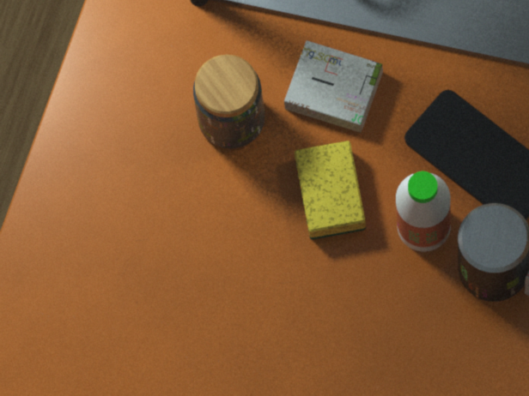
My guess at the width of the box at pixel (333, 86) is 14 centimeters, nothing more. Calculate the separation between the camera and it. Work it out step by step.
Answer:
Real span ≈ 8.7 cm
Edge pixels: (294, 74), (373, 98)
Span in pixels = √((373 − 294)² + (98 − 74)²) = 83 px
Focal length ≈ 4440 px
Distance = focal length × real span / span in pixels = 4440 × 8.7 / 83 = 465.4 cm
